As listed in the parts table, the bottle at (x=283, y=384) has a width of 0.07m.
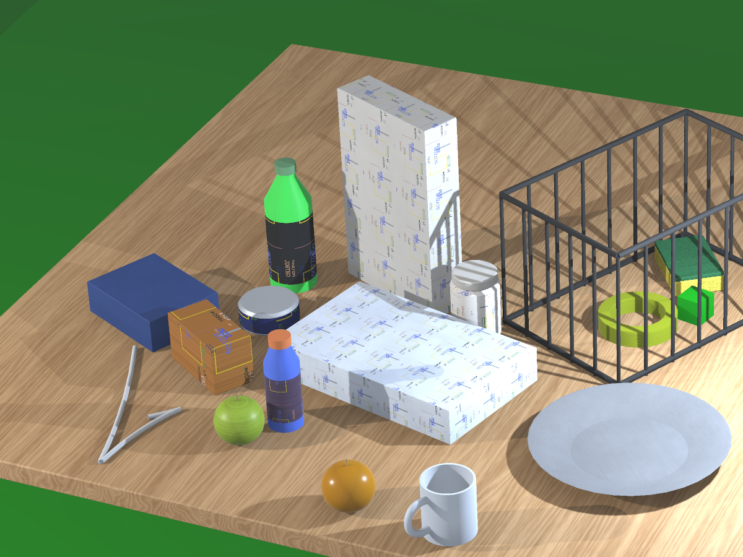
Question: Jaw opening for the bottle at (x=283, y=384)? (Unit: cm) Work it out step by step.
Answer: Real size = 7.0 cm (your figure)
So the width is 7.0 cm.
